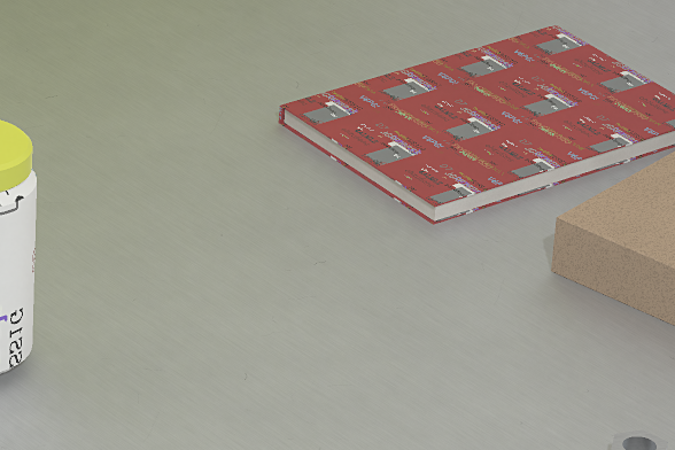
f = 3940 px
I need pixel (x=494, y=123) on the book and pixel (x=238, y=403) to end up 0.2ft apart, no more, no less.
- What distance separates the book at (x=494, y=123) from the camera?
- 7.1ft
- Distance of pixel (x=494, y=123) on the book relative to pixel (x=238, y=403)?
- 1.1ft
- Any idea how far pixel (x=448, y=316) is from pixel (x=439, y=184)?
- 0.4ft
